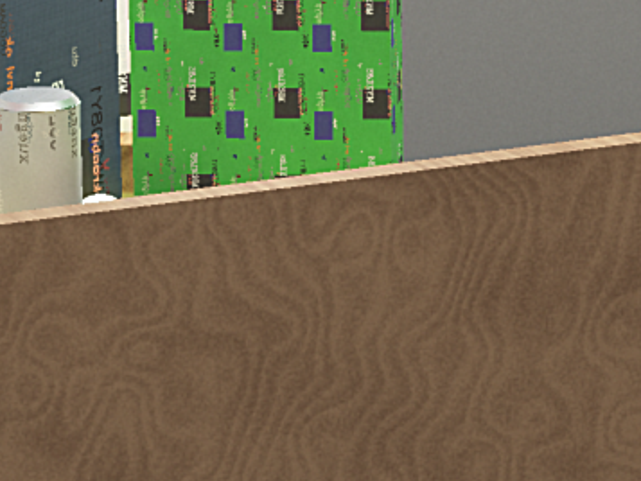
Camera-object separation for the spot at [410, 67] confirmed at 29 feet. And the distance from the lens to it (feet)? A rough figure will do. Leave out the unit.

29

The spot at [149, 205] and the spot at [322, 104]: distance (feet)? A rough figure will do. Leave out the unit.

2

